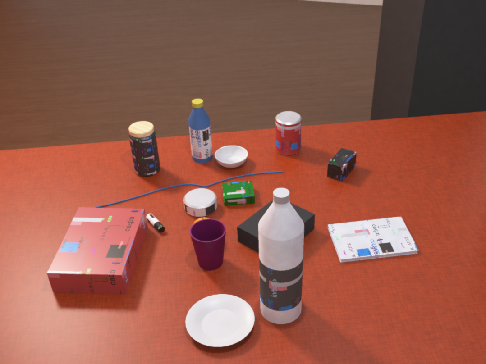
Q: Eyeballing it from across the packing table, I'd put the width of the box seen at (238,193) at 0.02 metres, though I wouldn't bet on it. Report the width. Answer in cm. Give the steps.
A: Depth ≈ 159.4 cm
Opposite edges: (223, 194), (254, 192)
Apparent size = sqrt((254 - 223)^2 + (194 - 192)^2) = 31 px
Focal length ≈ 610 px
Physical size = depth * apparent size / focal length = 159.4 * 31 / 610 = 8.1 cm
